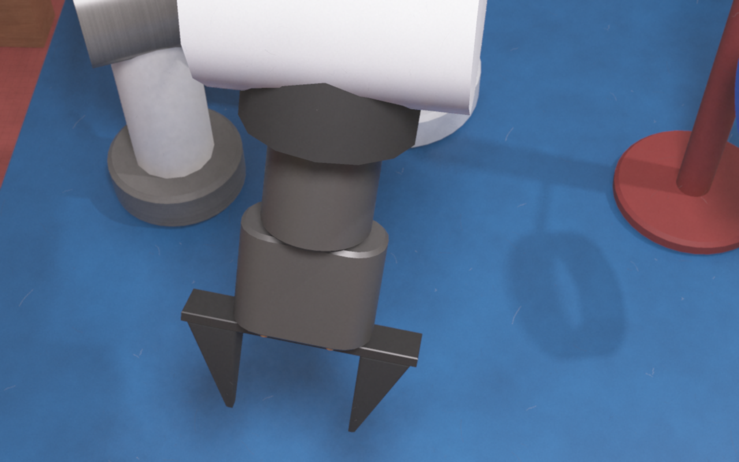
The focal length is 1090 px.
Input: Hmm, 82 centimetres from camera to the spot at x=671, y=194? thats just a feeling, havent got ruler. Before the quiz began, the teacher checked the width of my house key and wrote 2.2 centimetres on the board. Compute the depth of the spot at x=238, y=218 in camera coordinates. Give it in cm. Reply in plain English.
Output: About 84.9 cm from the camera.
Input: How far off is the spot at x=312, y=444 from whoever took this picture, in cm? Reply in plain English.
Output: It's about 72.7 cm away.
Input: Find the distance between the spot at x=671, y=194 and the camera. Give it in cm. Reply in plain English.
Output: About 84.1 cm.
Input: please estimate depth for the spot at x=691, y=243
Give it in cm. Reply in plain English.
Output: 81.3 cm or so.
